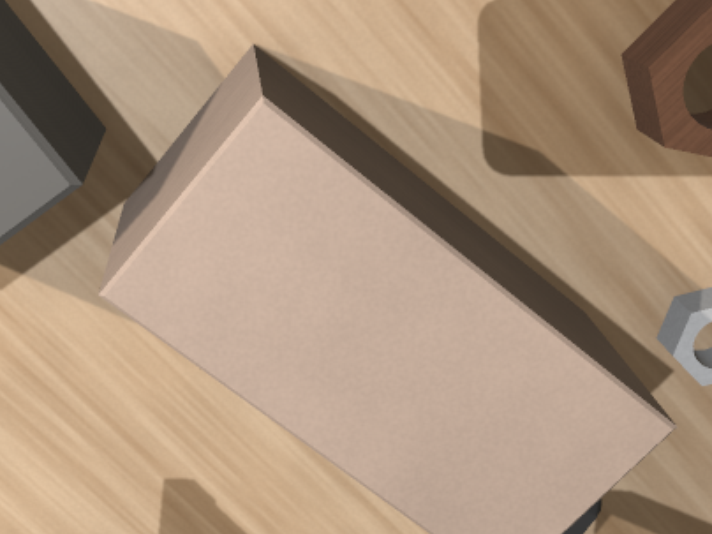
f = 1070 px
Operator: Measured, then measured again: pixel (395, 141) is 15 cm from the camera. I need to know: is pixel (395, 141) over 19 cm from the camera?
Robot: no
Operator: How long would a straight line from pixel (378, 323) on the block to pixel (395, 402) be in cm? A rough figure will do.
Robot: ~1 cm
